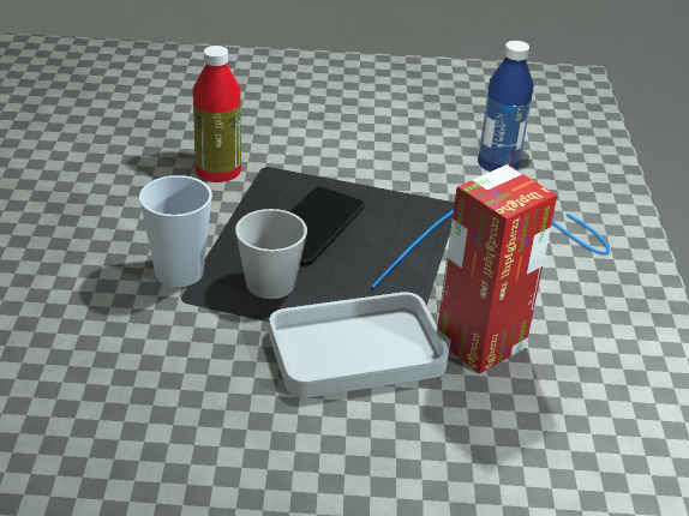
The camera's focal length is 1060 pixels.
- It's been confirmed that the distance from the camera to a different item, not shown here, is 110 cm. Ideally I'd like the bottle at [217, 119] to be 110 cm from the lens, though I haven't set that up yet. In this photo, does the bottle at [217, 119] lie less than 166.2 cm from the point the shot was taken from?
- Yes
